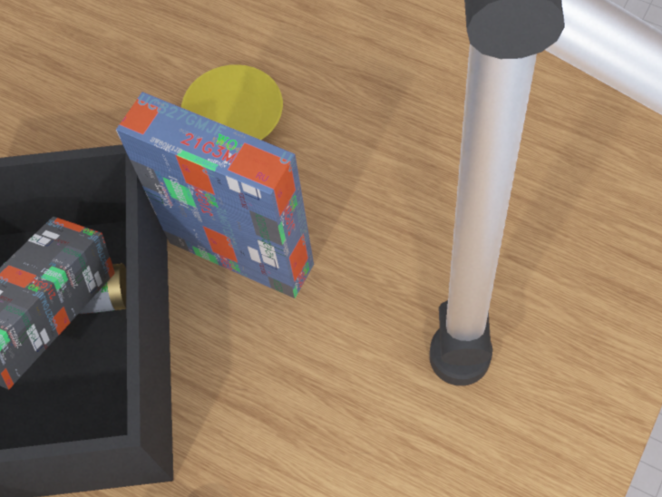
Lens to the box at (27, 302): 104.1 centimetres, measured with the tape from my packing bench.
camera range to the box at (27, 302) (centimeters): 104.1
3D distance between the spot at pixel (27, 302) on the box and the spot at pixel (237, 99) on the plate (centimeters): 44.5
